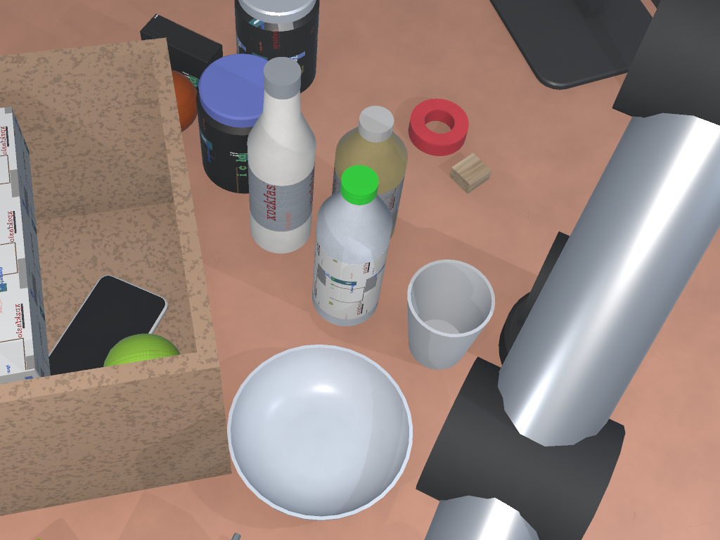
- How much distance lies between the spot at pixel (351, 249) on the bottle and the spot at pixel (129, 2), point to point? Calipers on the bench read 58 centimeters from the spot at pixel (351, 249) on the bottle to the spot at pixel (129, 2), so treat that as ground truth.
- 58 centimeters
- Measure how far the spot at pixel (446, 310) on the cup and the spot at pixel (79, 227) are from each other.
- 43.4 centimeters
